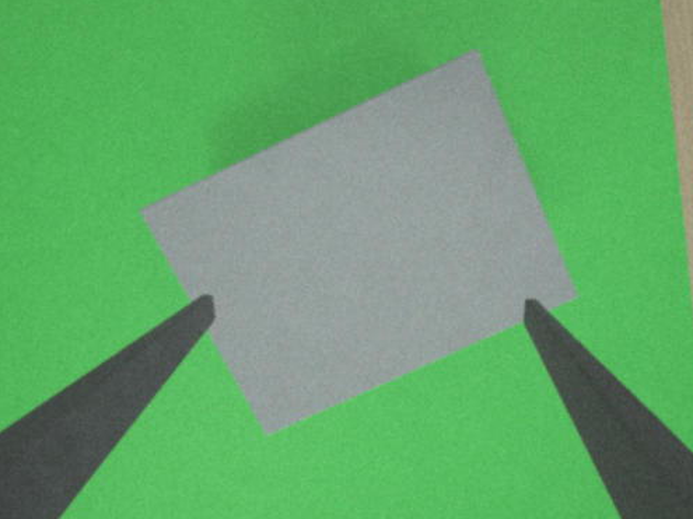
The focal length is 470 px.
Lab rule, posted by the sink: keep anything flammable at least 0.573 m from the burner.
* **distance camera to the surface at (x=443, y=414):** 0.341 m
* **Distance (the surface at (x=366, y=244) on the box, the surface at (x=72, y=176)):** 0.219 m
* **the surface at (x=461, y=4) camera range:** 0.279 m
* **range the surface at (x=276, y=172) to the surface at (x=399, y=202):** 0.058 m
